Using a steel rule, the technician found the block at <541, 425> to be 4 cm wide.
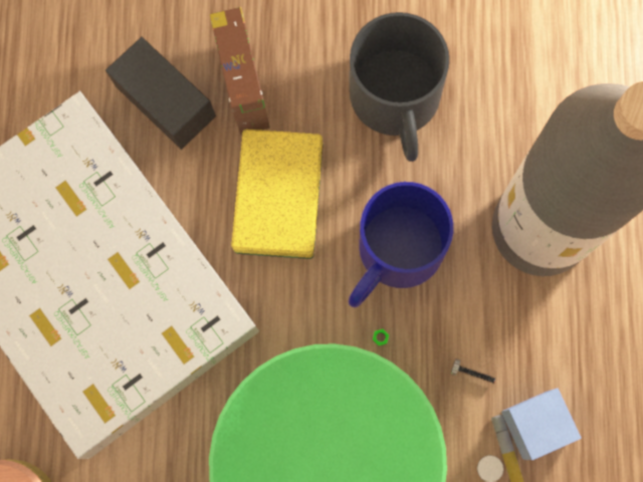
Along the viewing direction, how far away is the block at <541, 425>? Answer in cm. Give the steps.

Real span = 4.0 cm, as given
Edges: (513, 437), (568, 412)
Apparent span = √((568 − 513)² + (437 − 412)²) = 60 px
Focal length ≈ 980 px
Distance = focal length × real span / apparent span = 980 × 4.0 / 60 = 65.3 cm
